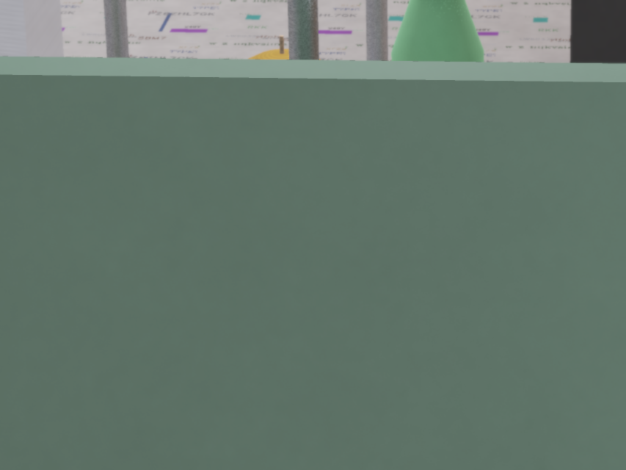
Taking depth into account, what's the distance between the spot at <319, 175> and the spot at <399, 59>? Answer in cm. Roughly 40.5 cm in a straight line.
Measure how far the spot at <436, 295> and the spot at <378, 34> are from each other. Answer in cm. That's roughly 66 cm.
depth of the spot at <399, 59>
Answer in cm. 127 cm.
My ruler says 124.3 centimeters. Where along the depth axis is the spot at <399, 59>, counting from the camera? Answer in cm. From what you told me, 124.3 cm.
